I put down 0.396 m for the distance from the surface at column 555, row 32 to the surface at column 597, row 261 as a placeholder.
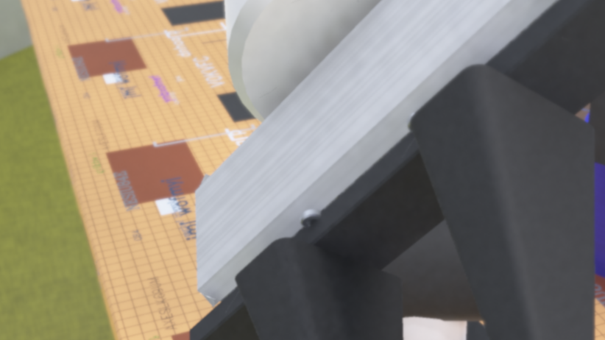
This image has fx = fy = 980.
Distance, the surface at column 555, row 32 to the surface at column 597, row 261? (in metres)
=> 0.528 m.
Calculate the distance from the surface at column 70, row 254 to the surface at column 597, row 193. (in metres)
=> 1.635 m.
